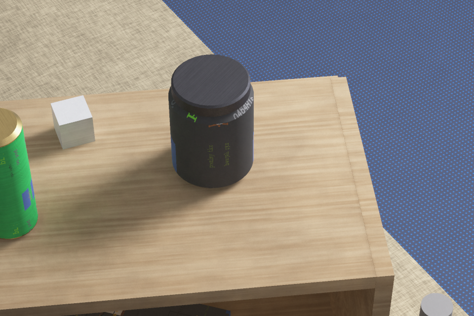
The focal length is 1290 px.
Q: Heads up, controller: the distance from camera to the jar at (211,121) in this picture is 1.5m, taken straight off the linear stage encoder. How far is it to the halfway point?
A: 0.75m
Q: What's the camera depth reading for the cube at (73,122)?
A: about 1.61m
